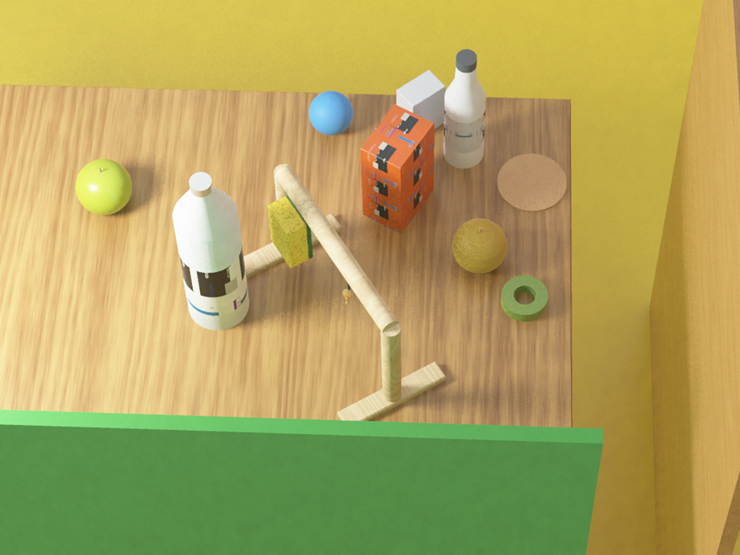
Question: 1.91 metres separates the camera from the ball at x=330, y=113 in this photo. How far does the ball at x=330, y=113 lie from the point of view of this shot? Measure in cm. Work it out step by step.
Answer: Distance = 191.0 cm, as given
There's nothing to calculate: the depth is 191.0 cm.
